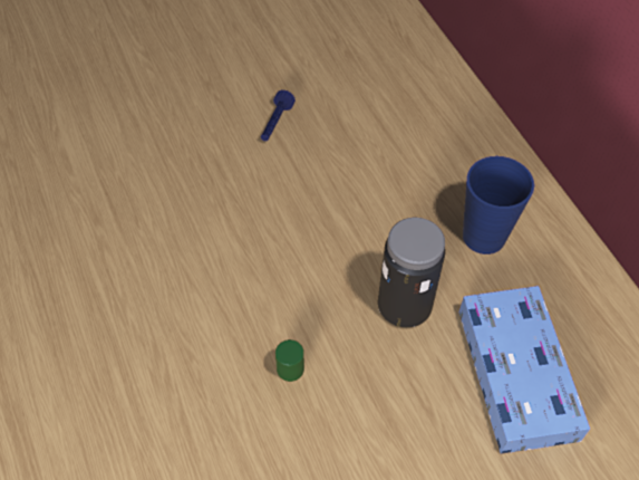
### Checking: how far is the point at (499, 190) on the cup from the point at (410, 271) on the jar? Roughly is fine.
21 cm

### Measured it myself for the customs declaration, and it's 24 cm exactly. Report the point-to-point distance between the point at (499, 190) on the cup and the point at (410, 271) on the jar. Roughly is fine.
24 cm

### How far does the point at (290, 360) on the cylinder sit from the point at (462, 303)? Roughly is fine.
25 cm

